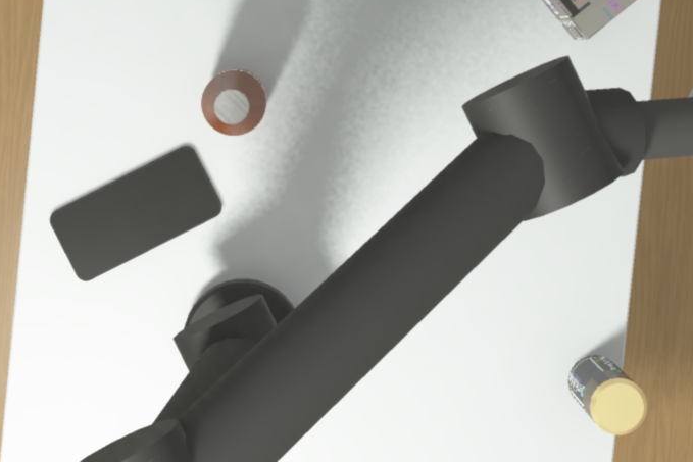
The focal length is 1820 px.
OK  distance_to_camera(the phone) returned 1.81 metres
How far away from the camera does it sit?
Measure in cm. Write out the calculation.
Distance from the camera = 181.0 cm, as given
There's nothing to calculate: the depth is 181.0 cm.
